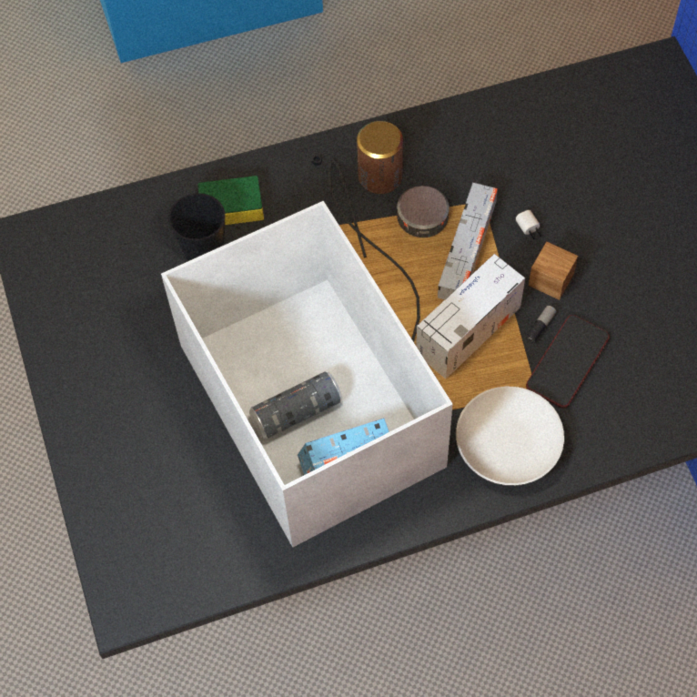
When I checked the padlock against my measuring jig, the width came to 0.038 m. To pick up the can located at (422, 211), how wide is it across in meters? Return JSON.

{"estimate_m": 0.08}

